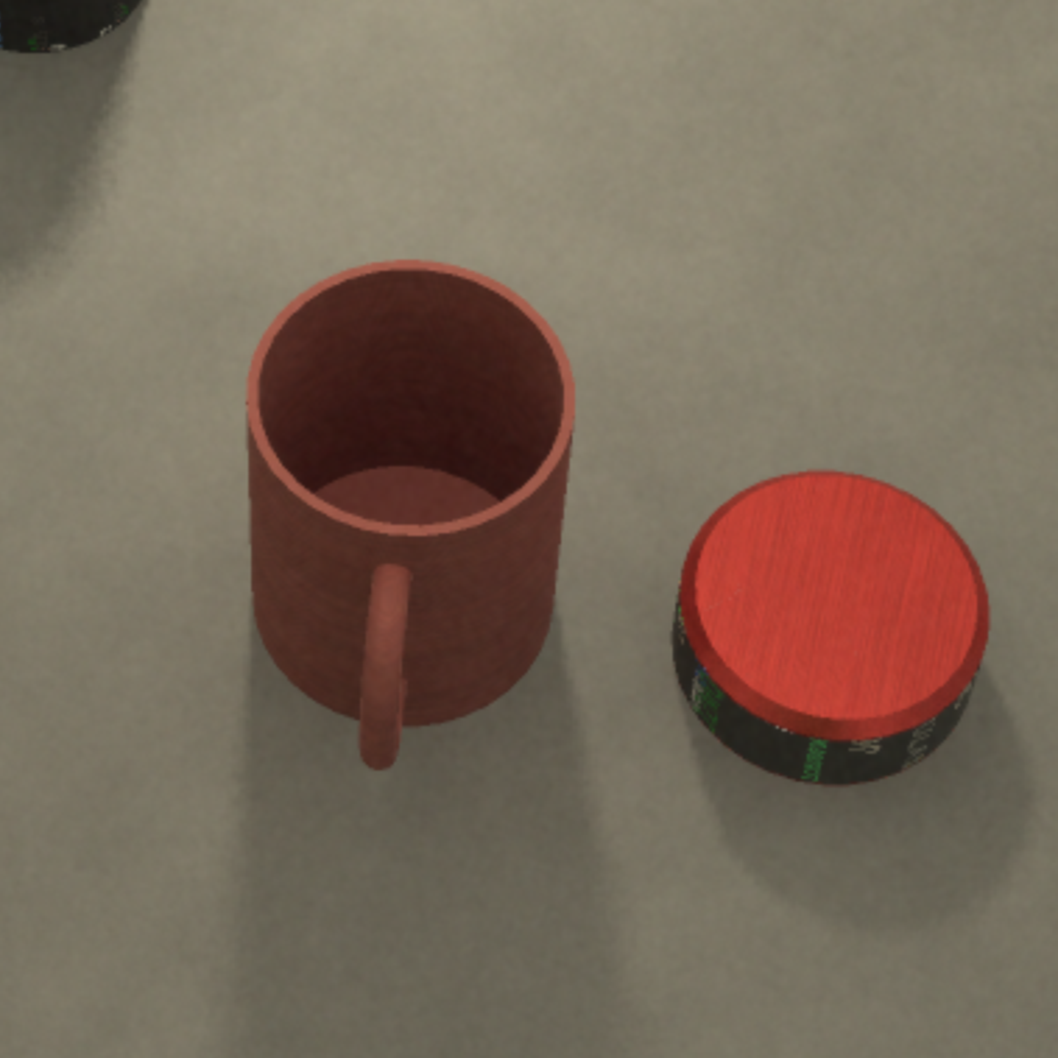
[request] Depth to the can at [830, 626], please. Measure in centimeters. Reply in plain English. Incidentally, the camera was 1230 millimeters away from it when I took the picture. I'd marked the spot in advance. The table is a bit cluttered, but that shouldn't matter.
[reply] It's 123 cm away.
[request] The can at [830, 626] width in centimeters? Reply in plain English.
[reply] 10.8 cm
